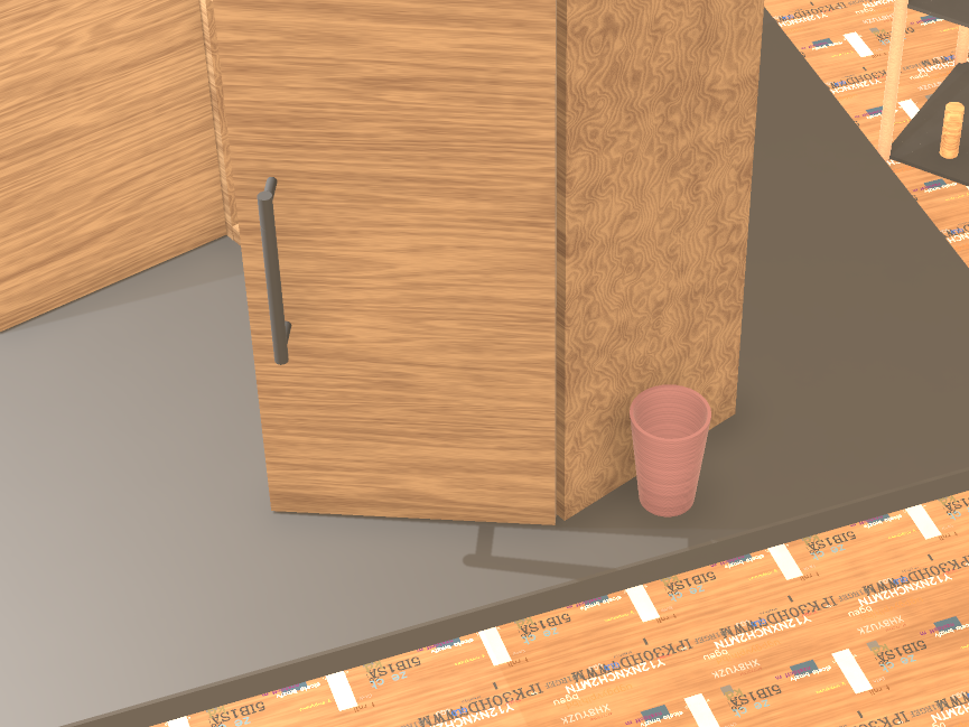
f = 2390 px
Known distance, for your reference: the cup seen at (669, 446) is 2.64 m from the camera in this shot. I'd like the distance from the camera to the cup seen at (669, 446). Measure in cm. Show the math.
Depth ≈ 264.0 cm (given)
So the depth is 264.0 cm.
